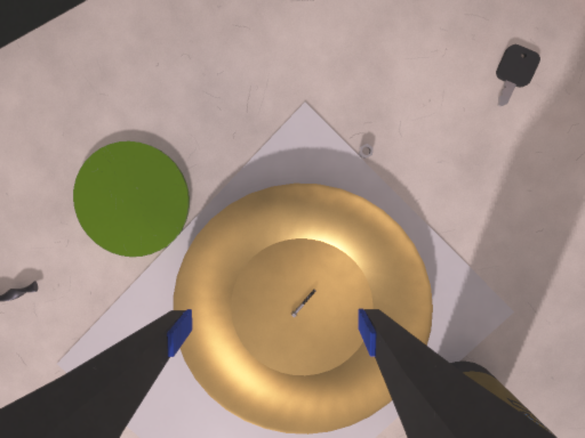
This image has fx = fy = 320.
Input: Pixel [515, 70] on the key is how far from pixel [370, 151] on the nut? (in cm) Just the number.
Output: 12.1
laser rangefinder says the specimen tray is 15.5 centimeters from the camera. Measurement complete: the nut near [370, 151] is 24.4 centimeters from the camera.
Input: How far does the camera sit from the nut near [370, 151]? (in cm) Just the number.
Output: 24.4
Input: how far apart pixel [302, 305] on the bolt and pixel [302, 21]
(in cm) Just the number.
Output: 21.6
